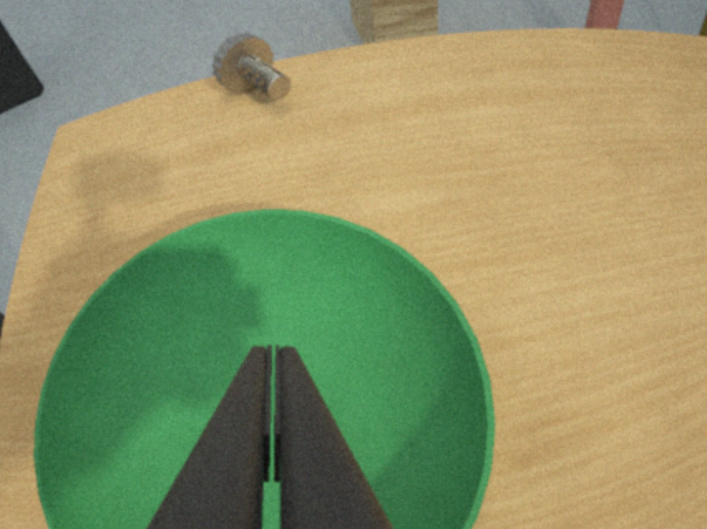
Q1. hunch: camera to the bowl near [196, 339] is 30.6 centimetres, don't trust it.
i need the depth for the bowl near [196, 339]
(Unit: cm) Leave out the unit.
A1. 22

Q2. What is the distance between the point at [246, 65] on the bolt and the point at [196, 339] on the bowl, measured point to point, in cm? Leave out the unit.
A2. 20.4

